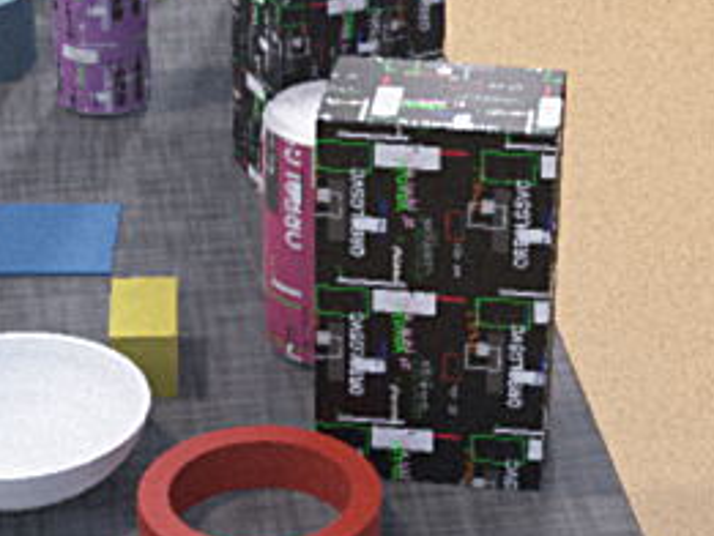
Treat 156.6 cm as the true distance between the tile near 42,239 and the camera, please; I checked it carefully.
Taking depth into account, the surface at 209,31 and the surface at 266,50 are 30 cm apart.
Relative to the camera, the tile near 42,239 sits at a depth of 156.6 cm.
